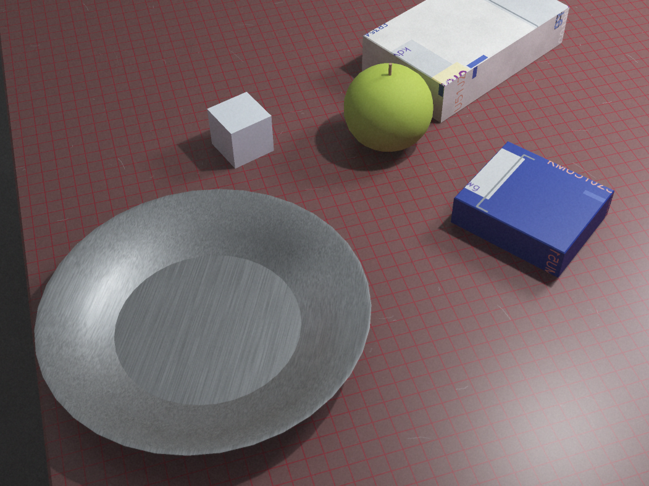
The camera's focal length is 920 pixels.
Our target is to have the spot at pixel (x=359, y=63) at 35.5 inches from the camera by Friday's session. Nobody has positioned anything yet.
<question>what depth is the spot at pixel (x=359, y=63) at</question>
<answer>32.2 inches</answer>
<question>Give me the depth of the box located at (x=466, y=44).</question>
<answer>30.3 inches</answer>
